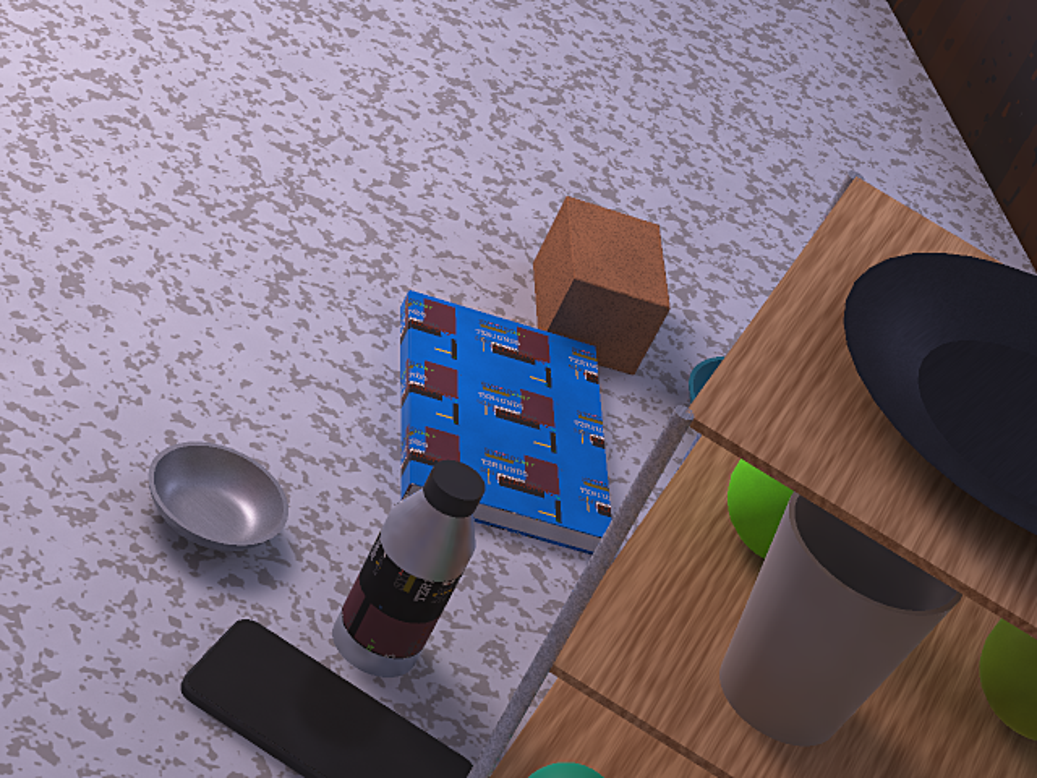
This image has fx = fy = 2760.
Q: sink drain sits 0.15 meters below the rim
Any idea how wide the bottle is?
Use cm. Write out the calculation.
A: Distance ≈ 146.1 cm
Opposite edges: (374, 547), (455, 588)
Size in the image = √((455 - 374)² + (588 - 547)²) = 91 px
Actual size = distance · size in the image / focal length = 146.1 · 91 / 2760 = 4.8 cm
